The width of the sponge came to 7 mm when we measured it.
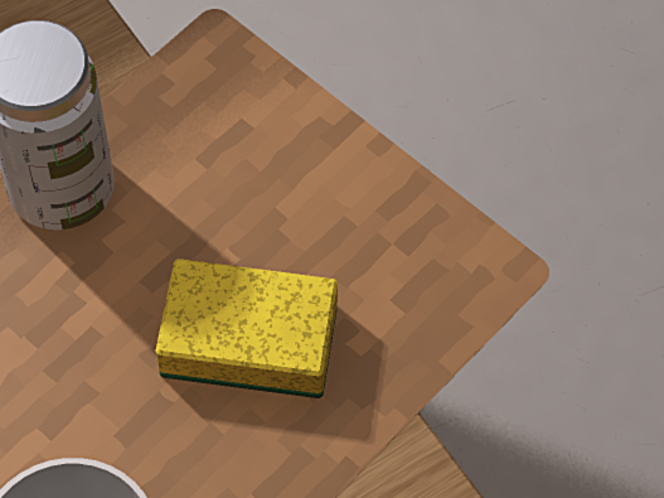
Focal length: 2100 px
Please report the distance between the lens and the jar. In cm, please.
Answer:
113 centimeters.
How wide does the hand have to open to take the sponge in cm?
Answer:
7 mm can't be right. It looks like about 7 centimeters.
